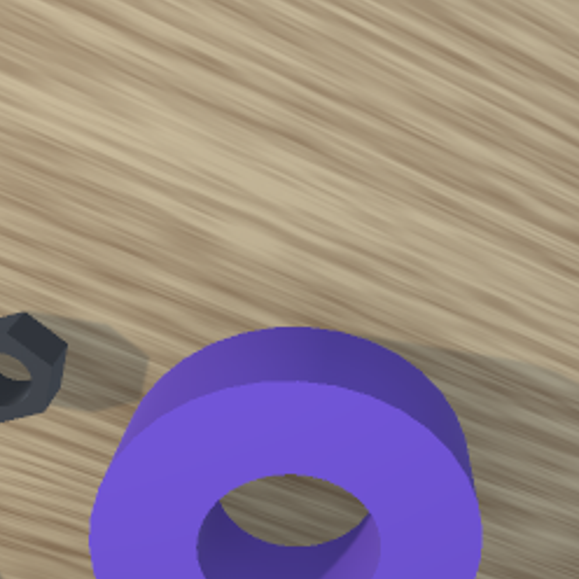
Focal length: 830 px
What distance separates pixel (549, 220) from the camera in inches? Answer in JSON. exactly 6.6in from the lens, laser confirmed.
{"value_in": 6.6}
